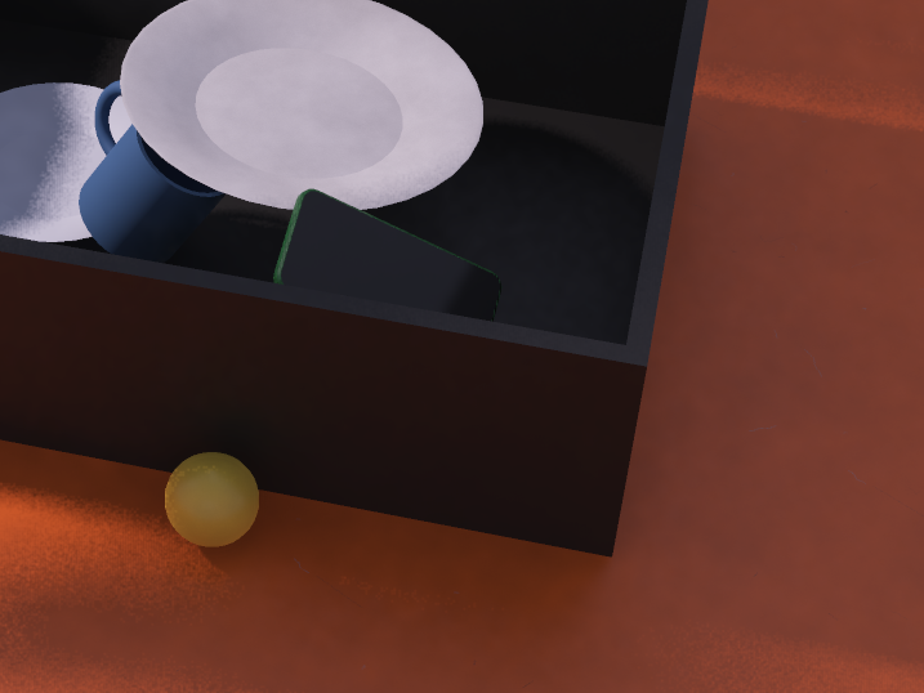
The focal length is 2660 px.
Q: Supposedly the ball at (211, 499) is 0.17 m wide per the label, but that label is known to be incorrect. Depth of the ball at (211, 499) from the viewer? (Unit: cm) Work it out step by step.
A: True size: about 5.5 cm
Endpoints: (165, 499), (258, 499)
Apparent size = 258 - 165 = 93 px
Distance from the camera = focal length * true size / apparent size = 2660 * 5.5 / 93 = 157.3 cm
